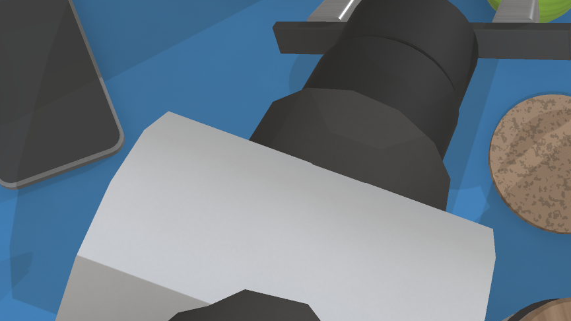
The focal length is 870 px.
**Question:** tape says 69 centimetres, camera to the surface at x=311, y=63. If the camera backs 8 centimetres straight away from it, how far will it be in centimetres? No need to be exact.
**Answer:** 77 centimetres

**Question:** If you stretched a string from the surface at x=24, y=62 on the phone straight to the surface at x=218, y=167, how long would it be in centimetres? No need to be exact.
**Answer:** 39 centimetres

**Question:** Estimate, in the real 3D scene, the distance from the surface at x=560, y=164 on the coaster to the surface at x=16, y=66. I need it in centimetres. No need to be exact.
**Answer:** 42 centimetres

